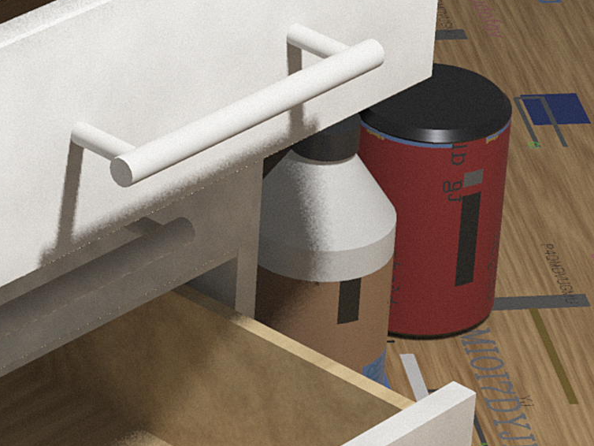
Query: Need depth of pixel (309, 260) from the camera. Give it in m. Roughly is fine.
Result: 1.6 m
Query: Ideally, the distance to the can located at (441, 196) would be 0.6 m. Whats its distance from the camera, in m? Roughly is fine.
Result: 1.7 m
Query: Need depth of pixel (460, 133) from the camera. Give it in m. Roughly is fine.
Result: 1.7 m
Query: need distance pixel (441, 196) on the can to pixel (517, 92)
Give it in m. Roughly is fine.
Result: 0.3 m
